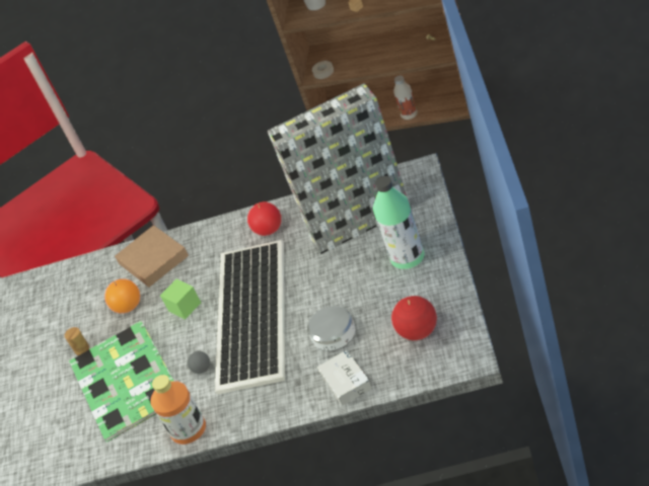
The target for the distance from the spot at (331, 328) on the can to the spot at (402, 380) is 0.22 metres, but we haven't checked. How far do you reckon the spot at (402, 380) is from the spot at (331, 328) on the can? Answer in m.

0.17 metres.

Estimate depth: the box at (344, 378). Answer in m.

2.11 metres.

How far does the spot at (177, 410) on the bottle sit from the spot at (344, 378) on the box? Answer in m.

0.29 metres.

